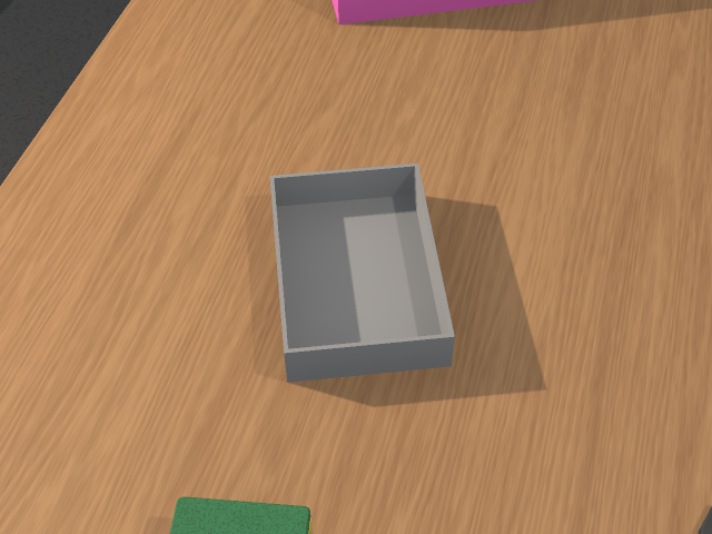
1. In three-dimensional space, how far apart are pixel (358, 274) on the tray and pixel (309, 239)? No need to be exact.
~4 cm
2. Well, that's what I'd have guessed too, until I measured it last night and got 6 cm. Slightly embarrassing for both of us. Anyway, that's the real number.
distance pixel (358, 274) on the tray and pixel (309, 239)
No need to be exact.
6 cm
